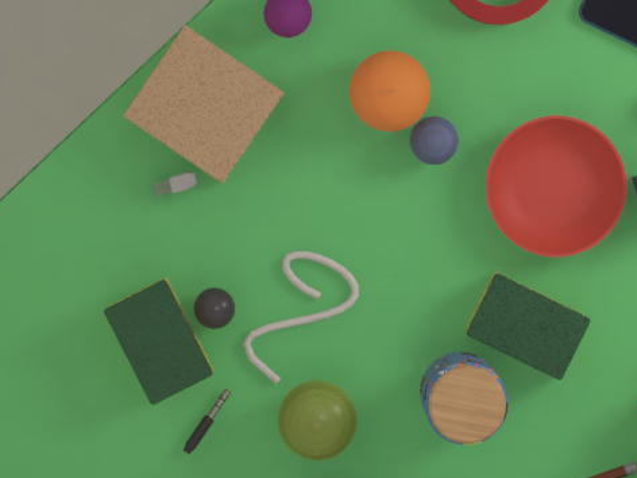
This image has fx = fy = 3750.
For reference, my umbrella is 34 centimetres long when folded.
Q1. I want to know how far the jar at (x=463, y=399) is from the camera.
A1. Its depth is about 316 centimetres.

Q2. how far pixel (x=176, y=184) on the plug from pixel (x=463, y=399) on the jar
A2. Approximately 33 centimetres.

